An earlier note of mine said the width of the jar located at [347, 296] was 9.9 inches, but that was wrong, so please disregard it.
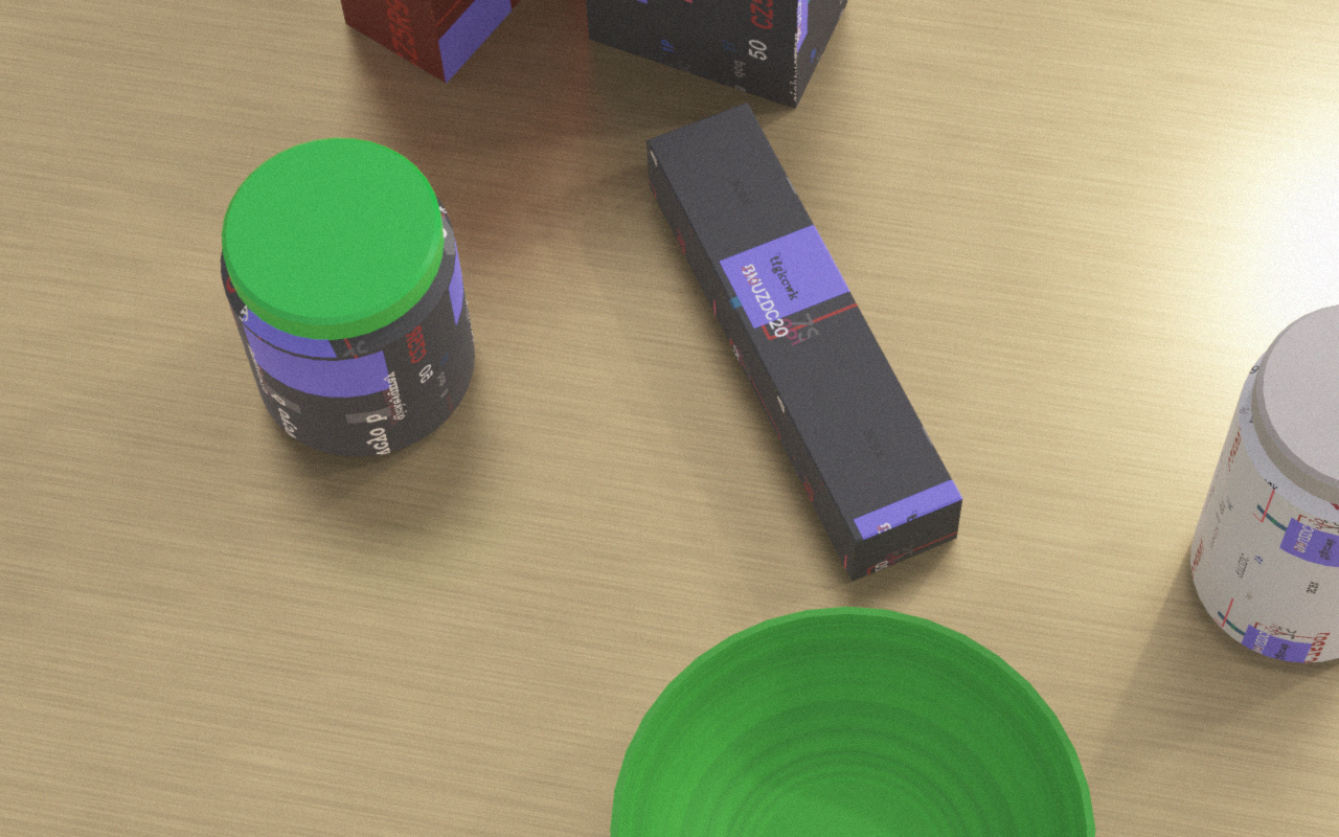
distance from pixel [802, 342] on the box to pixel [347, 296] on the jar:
7.2 inches
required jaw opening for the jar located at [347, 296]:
3.4 inches
